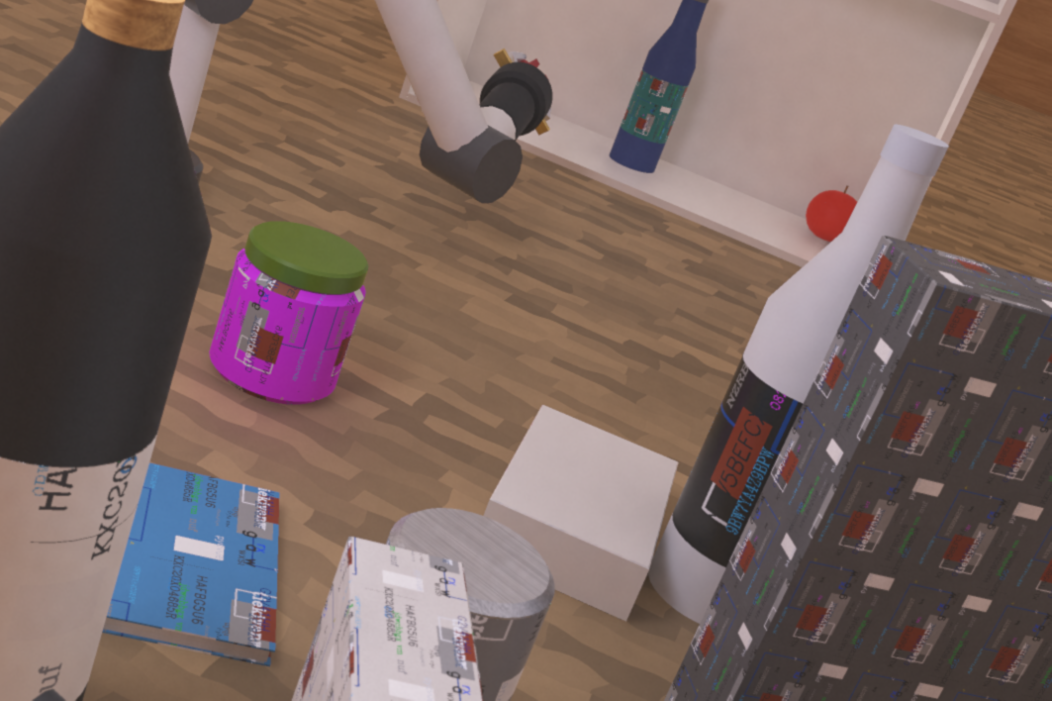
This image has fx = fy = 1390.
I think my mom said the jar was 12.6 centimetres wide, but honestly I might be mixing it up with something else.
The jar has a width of 8.4 centimetres.
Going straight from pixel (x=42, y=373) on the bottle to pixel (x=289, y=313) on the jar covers 41.3 centimetres.
